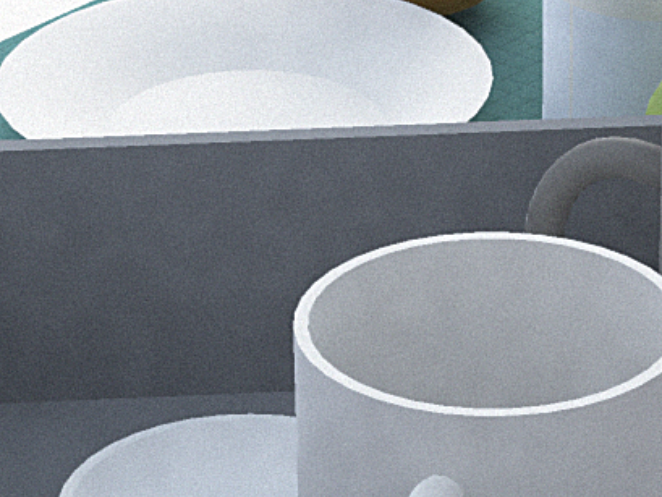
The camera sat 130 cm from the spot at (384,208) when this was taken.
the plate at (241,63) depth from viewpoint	156.2 cm
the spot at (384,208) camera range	130 cm
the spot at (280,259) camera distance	130.6 cm
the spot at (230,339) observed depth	131.8 cm
